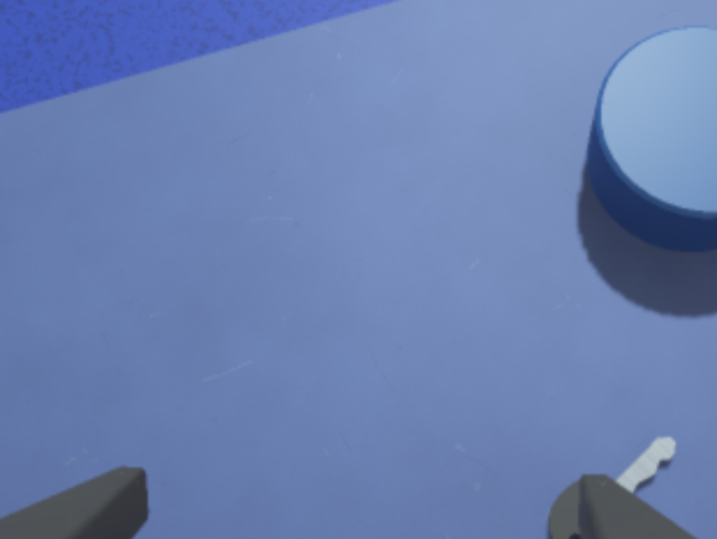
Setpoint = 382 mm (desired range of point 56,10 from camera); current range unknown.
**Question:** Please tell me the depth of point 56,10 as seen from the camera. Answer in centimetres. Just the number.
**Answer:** 34.4

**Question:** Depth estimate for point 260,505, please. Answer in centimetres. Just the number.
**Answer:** 27.4

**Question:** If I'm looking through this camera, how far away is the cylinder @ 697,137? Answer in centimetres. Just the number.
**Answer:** 26.2

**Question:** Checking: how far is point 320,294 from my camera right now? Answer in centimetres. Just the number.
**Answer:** 29.4

